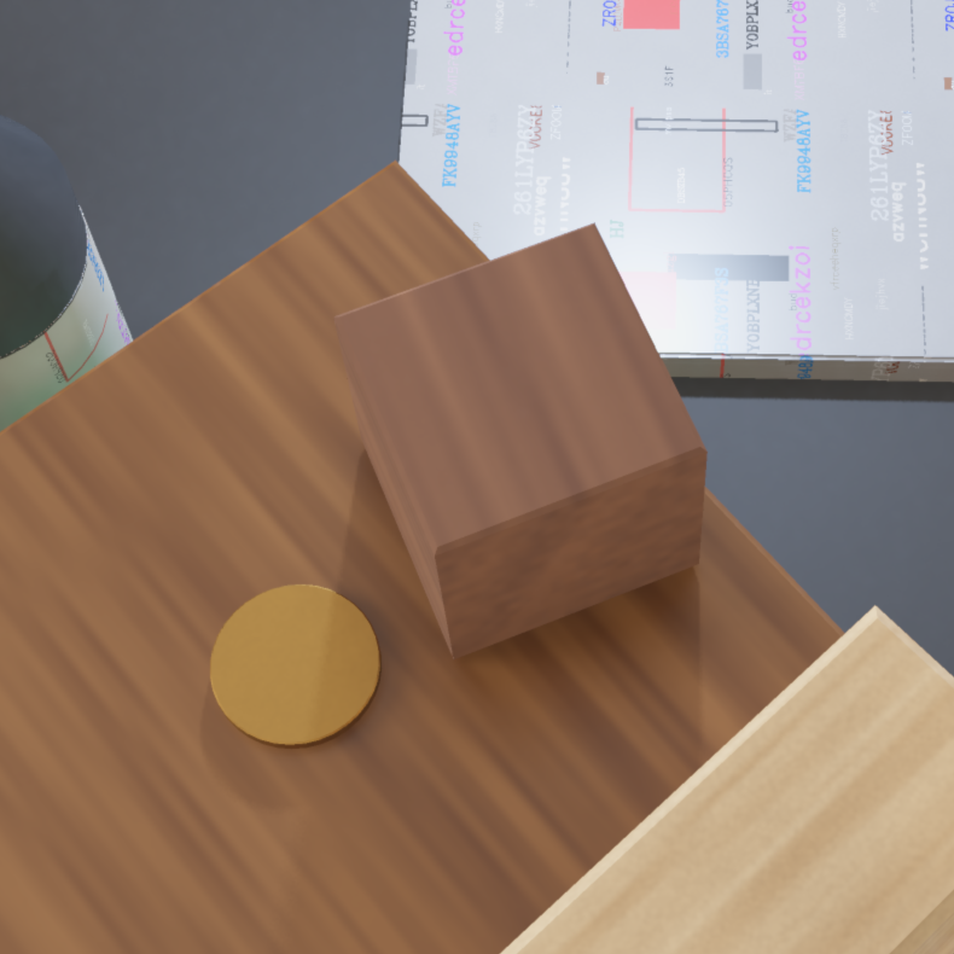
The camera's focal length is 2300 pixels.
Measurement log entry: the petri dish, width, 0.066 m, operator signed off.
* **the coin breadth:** 0.02 m.
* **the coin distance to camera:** 0.272 m.
